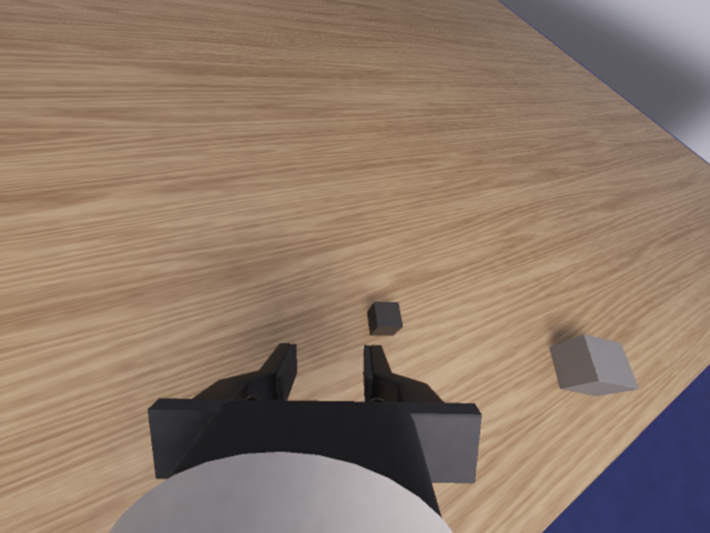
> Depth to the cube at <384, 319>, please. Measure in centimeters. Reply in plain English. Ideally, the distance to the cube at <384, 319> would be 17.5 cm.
22.2 cm or so.
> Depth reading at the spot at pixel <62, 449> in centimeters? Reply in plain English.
Roughly 15.7 cm from the viewpoint.
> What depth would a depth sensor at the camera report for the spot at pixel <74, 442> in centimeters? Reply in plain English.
Its depth is about 15.9 cm.
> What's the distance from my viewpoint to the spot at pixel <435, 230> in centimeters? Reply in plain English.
Roughly 31.5 cm.
